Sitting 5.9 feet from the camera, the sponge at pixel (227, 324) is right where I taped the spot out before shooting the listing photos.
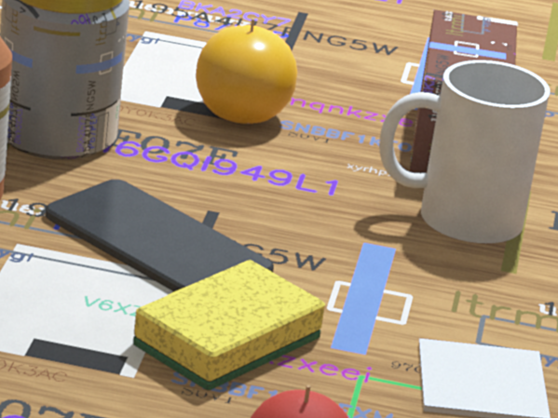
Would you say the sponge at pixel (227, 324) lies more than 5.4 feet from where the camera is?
yep
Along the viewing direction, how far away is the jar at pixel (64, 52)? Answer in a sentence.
The camera is 6.7 feet from the jar at pixel (64, 52).
